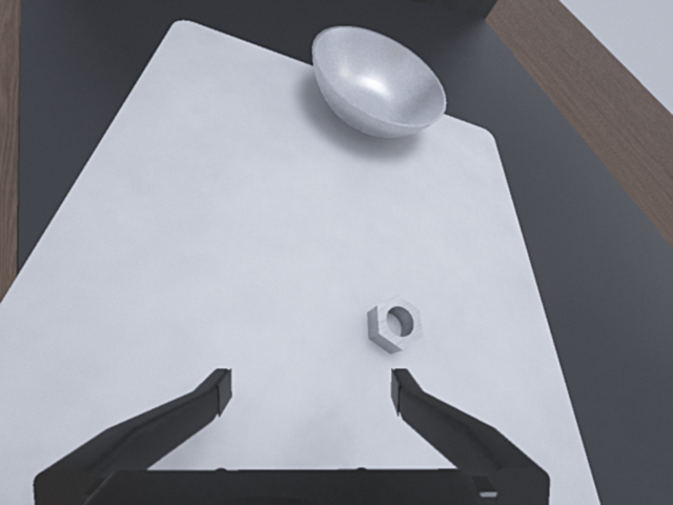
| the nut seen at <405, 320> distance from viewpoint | 25.2 centimetres |
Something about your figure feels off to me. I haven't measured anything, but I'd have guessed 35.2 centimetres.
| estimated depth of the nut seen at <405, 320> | 25.2 centimetres |
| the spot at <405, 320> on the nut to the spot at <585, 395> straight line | 20.4 centimetres |
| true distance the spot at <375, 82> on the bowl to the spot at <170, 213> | 31 centimetres |
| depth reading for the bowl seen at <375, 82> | 39.6 centimetres |
